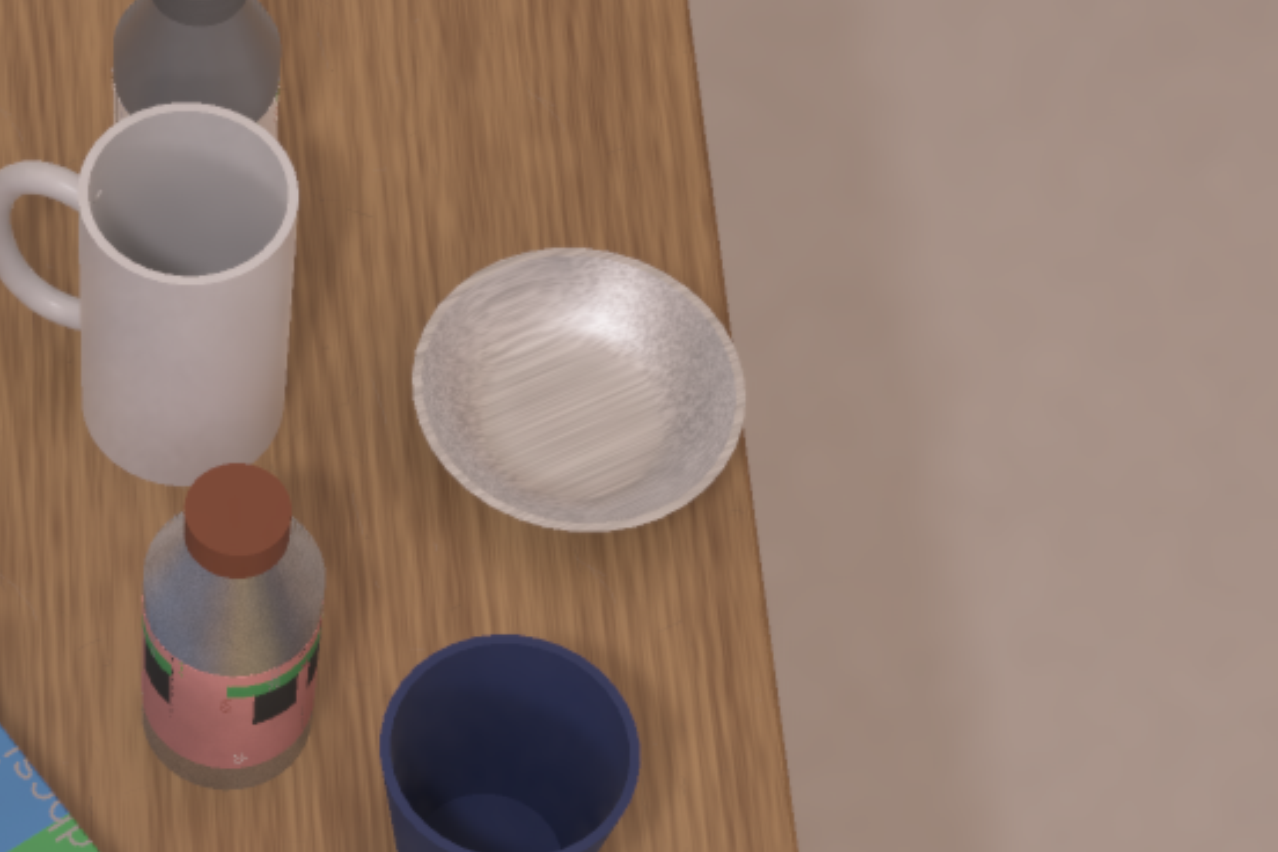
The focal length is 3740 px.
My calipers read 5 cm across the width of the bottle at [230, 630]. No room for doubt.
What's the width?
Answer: 5 cm
